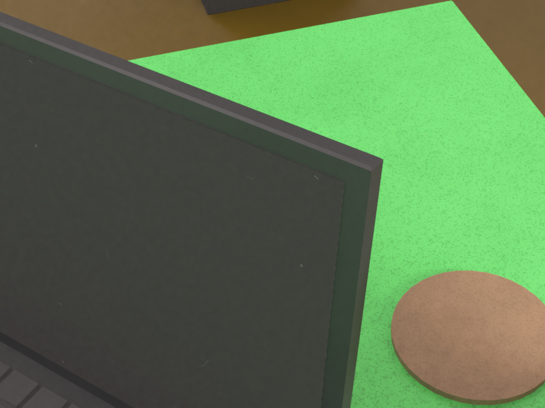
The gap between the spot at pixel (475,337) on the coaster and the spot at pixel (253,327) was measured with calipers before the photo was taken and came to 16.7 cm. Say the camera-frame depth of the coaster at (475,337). 50.2 cm
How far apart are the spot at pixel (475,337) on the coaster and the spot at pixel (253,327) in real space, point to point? 16.7 cm
